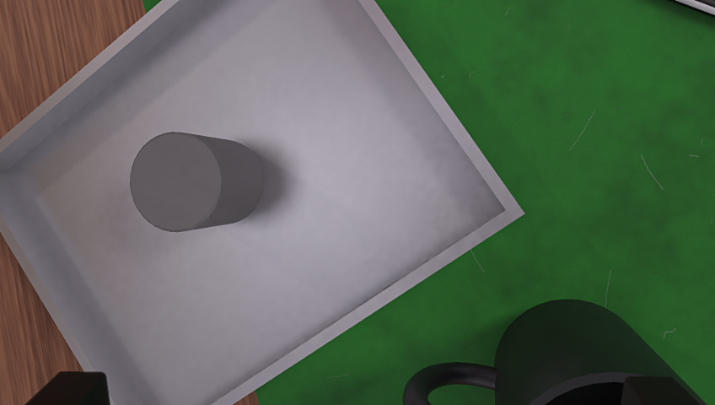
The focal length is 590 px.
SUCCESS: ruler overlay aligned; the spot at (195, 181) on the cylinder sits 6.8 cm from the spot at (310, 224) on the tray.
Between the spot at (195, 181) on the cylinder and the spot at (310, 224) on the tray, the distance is 6.8 cm.
